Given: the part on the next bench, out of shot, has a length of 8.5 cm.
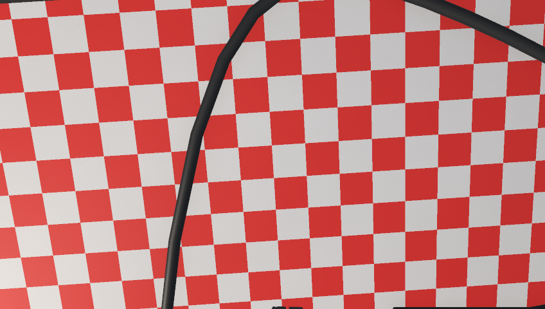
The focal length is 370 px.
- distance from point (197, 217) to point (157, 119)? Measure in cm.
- 4.4 centimetres
